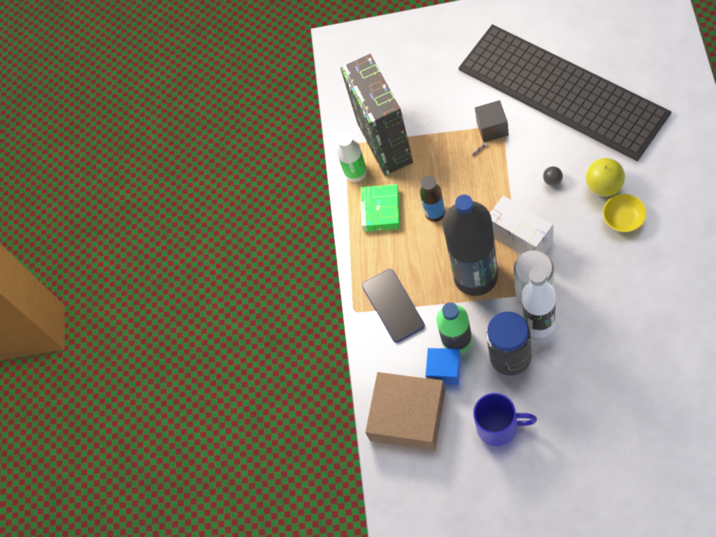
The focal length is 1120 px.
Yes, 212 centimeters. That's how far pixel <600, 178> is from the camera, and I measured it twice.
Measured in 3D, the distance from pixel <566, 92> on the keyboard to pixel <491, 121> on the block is 17 centimeters.
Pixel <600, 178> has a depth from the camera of 212 centimeters.
